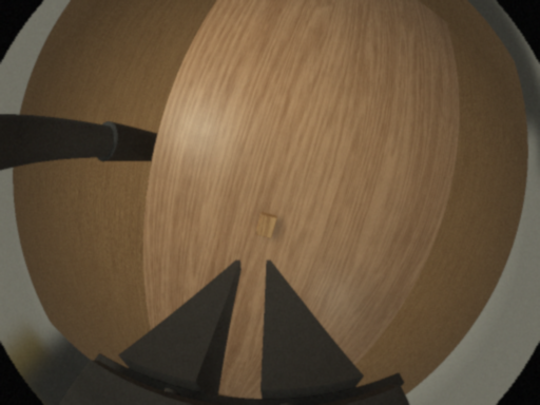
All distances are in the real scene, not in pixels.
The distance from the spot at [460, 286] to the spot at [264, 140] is 2647 millimeters.
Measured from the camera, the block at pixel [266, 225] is 312 millimeters away.
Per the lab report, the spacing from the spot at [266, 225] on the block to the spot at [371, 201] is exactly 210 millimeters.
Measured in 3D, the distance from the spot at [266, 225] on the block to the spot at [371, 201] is 210 millimeters.
